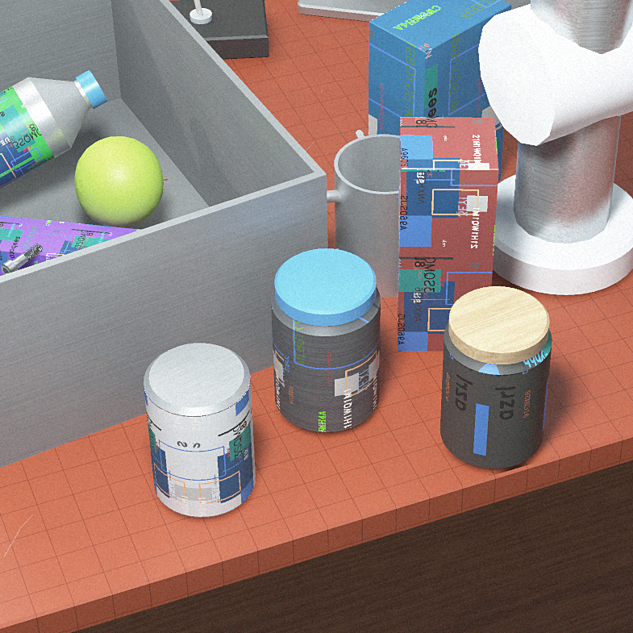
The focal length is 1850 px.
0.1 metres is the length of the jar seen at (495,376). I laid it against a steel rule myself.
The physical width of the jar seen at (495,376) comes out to 0.06 metres.
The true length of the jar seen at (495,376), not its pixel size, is 0.1 metres.
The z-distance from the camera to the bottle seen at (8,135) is 1.11 metres.
